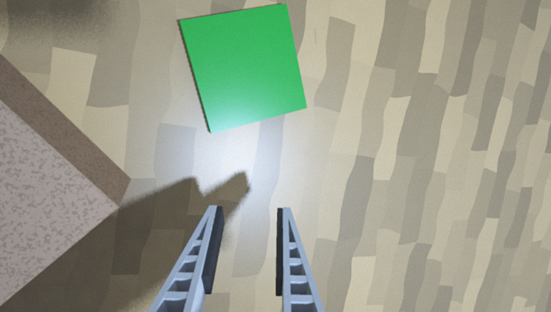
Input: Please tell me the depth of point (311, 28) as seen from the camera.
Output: 16.3 centimetres or so.
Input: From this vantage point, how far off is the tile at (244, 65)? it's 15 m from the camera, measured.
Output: That 15 m doesn't fit this picture. I'd estimate 15 centimetres.
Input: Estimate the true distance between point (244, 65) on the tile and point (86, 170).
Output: About 8.2 centimetres, straight-line.
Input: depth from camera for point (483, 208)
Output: The depth is 23 centimetres.
